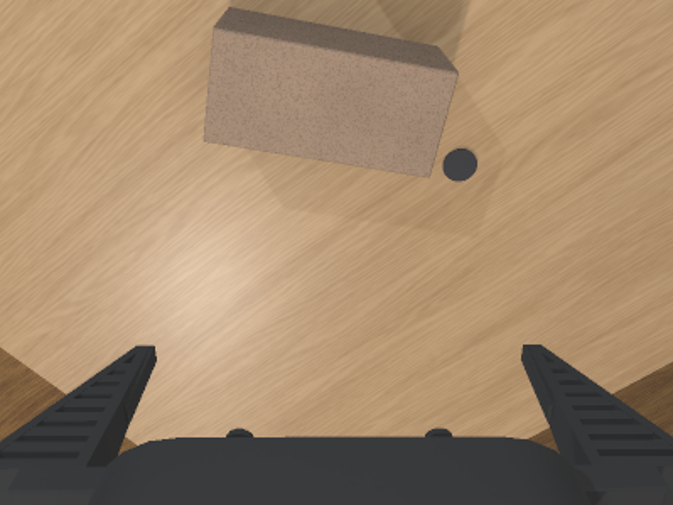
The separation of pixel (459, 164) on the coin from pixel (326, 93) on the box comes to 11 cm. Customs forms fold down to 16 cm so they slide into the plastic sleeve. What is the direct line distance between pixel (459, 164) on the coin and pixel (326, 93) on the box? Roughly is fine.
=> 11 cm
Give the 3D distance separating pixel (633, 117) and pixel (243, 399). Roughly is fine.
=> approximately 31 cm
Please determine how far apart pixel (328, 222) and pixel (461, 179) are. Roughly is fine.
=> approximately 8 cm
